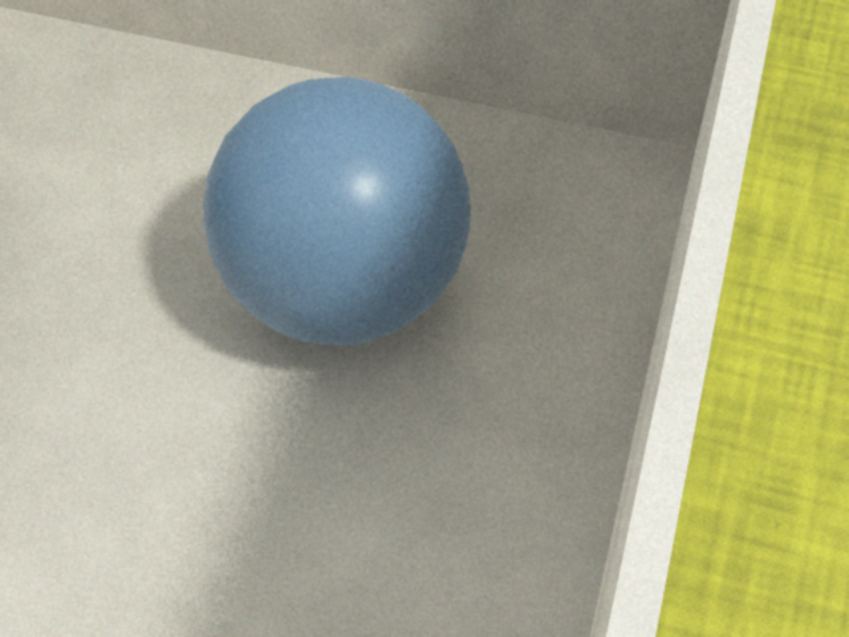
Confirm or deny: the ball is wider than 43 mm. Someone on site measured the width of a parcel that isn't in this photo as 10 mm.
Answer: Yes
